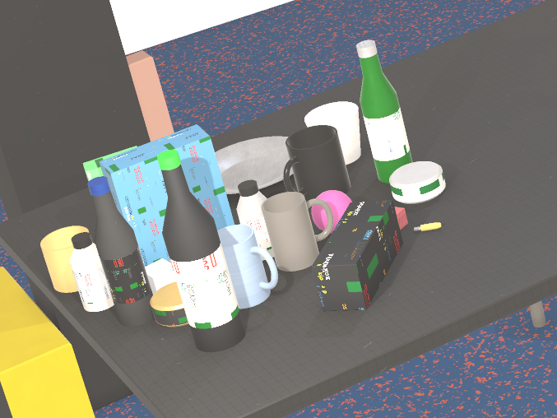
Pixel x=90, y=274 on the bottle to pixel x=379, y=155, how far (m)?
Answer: 0.51 meters
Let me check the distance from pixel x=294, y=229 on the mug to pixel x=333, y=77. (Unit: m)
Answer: 2.94 meters
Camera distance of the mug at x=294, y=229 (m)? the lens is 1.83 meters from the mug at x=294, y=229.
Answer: 1.83 meters
